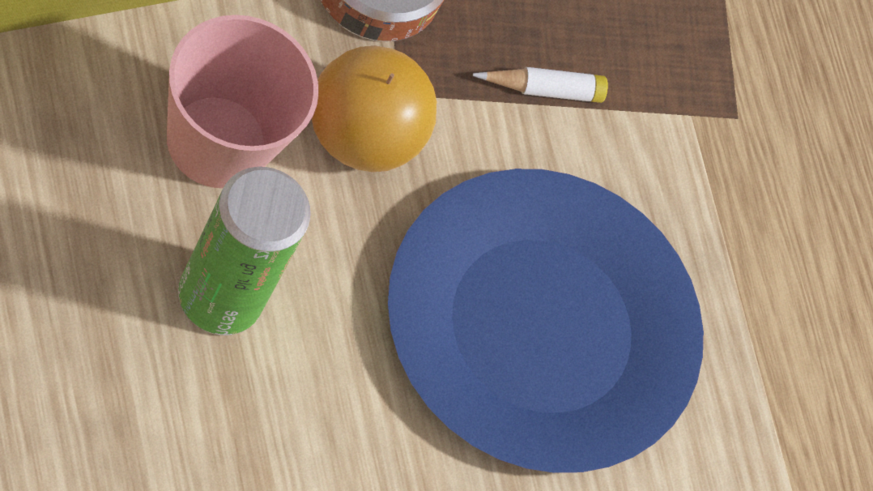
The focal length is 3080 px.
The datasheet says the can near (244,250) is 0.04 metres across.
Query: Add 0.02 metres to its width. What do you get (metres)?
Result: 0.06
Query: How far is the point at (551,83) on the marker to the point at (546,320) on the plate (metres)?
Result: 0.13
